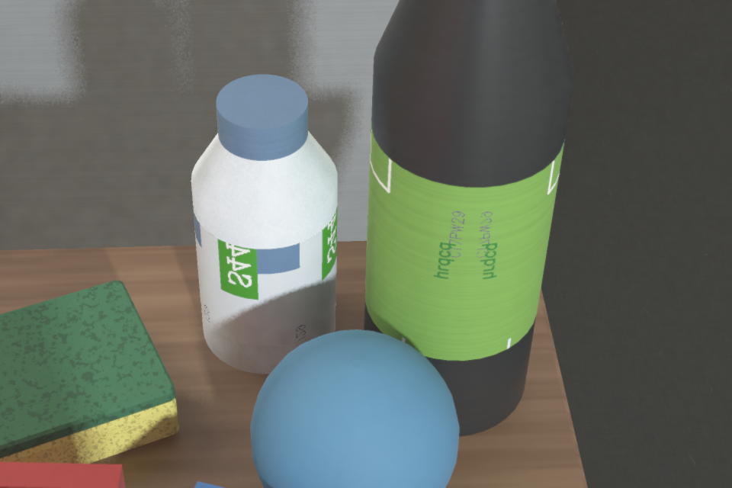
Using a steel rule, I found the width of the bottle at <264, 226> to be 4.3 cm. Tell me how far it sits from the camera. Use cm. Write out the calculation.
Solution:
Actual size ~ 4.3 cm, as given
Edge pixels: (194, 224), (336, 224)
Apparent size = 336 - 194 = 142 px
Focal length ~ 1340 px
Distance = focal length * actual size / apparent size = 1340 * 4.3 / 142 = 40.6 cm
